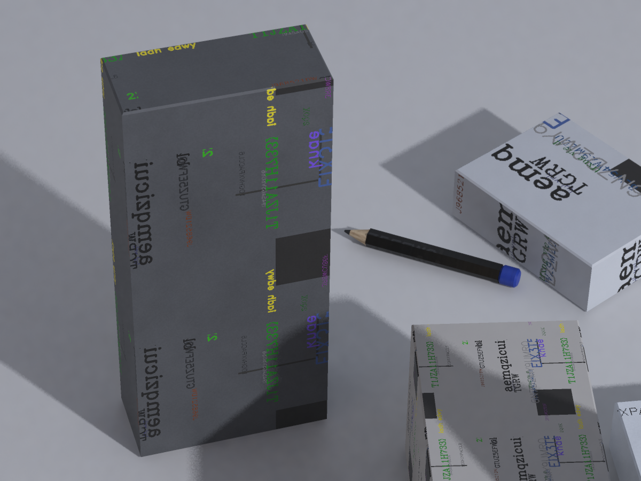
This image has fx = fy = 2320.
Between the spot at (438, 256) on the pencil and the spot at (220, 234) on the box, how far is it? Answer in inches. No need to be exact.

The distance is about 7 inches.

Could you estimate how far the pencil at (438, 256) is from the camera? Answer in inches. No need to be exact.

42 inches.

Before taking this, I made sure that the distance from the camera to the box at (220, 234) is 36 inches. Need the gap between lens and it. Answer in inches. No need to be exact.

36 inches.

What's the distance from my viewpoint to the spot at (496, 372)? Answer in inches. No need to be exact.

Depth: 36 inches.

